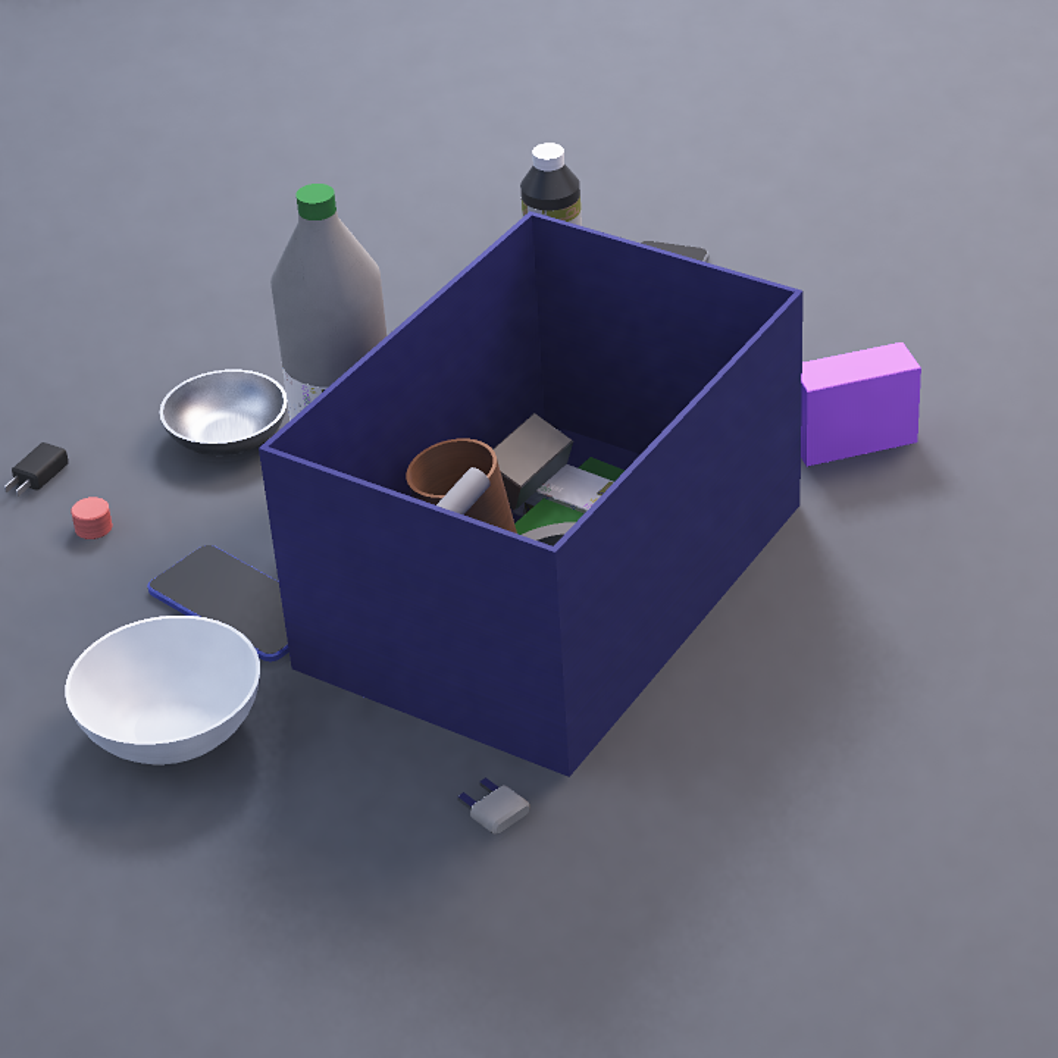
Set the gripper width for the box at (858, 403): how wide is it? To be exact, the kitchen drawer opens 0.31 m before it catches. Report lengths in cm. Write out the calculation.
Distance from the camera ≈ 222.7 cm
Edges: (801, 415), (919, 390)
Size in the image = sqrt((919 - 801)^2 + (415 - 390)^2) = 121 px
Focal length ≈ 2570 px
Actual size = distance from the camera * size in the image / focal length = 222.7 * 121 / 2570 = 10.5 cm
